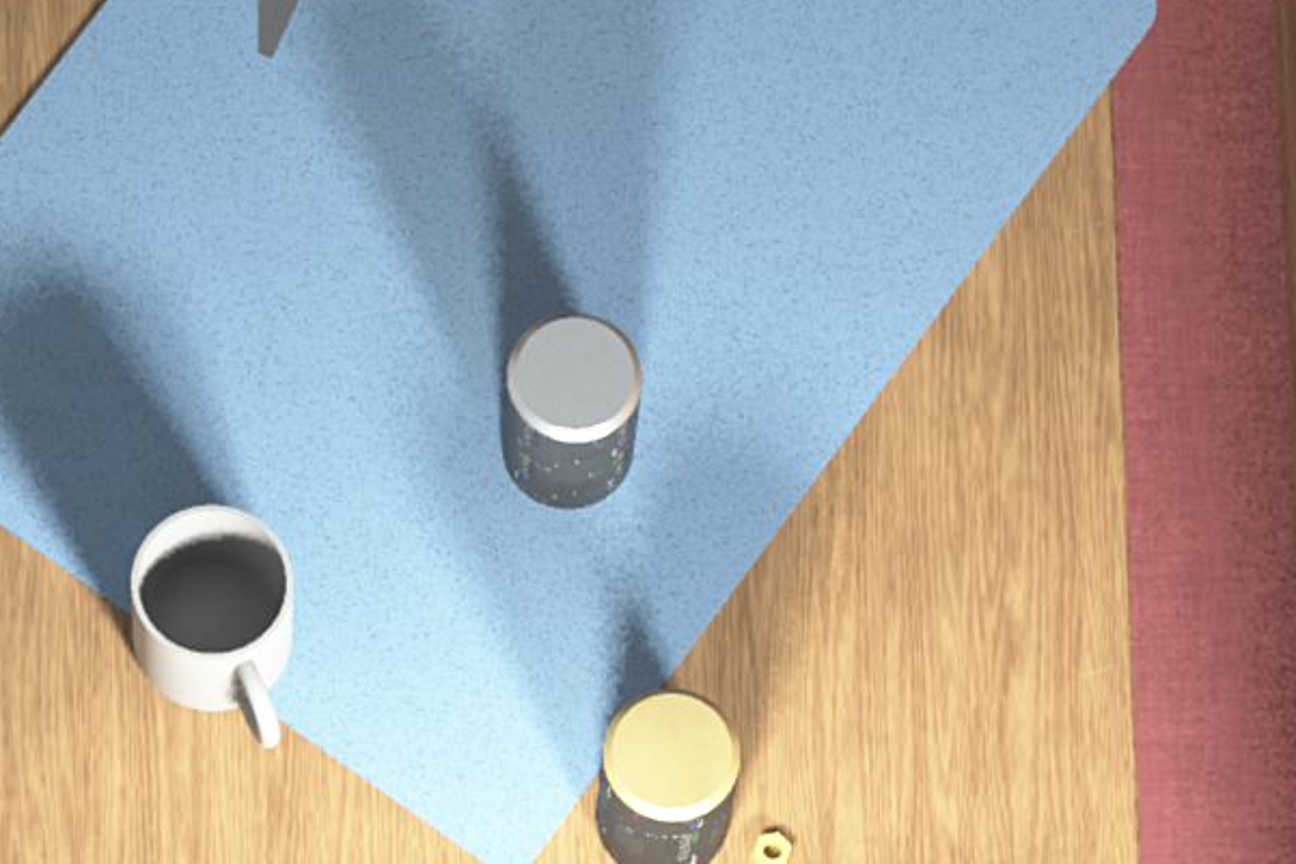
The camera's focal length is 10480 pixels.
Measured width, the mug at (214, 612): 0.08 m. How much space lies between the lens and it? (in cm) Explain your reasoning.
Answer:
Actual size ≈ 8.0 cm (as stated)
Endpoints: (134, 626), (290, 626)
Size in pixels = 290 - 134 = 156 px
Distance from the camera = focal length · actual size / size in pixels = 10480 · 8.0 / 156 = 537.4 cm
